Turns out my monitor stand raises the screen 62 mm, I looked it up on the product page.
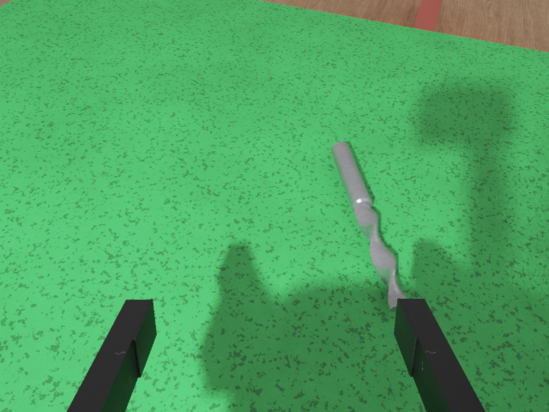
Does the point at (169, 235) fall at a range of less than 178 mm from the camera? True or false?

False

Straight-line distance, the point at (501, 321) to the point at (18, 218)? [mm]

231 mm

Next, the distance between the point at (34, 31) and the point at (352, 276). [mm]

330 mm

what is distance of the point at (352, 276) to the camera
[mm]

217 mm

